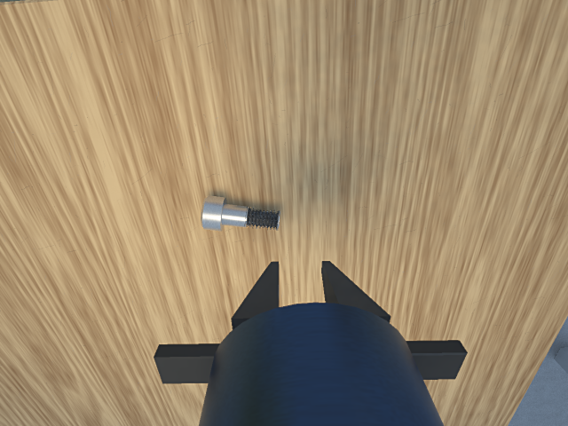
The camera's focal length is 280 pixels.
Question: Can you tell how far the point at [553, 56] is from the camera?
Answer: I'd estimate 21.4 cm.

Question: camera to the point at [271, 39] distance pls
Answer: Roughly 20.9 cm from the viewpoint.

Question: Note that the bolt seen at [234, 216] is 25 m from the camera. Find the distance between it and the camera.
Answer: Roughly 25 cm. The 25 m figure must have the wrong number or unit.

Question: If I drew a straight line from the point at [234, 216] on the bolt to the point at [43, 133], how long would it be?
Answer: Approximately 17.5 cm.

